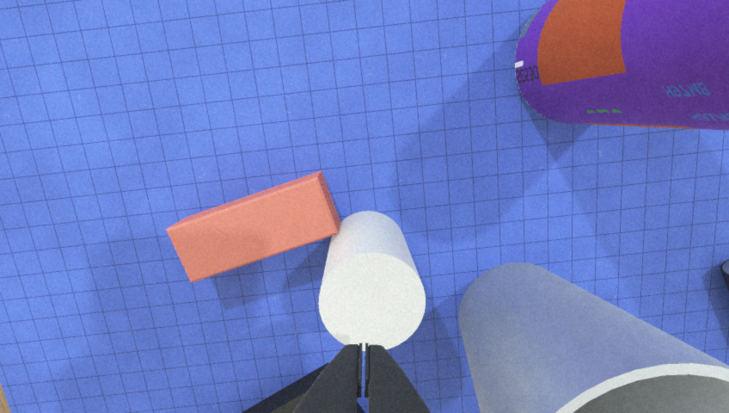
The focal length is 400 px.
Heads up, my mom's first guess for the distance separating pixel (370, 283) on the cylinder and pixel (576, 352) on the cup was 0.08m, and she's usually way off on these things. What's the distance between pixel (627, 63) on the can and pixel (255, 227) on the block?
0.135m.

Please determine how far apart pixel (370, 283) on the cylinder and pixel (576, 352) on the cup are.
0.062m.

